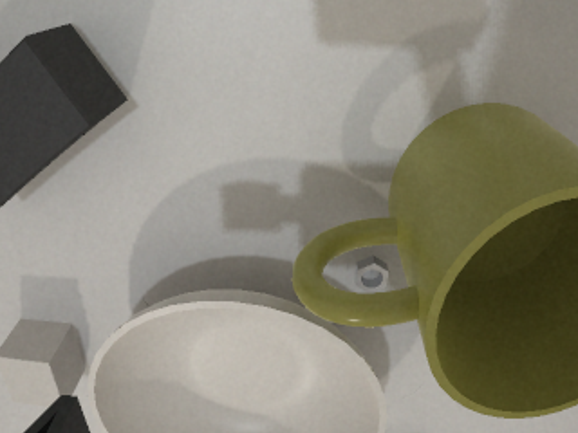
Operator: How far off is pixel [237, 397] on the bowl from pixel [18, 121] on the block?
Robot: 17 cm
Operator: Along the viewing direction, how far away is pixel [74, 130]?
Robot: 16 cm
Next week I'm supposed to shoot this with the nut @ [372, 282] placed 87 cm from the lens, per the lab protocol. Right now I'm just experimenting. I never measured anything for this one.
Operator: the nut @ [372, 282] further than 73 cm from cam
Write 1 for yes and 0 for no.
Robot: 0
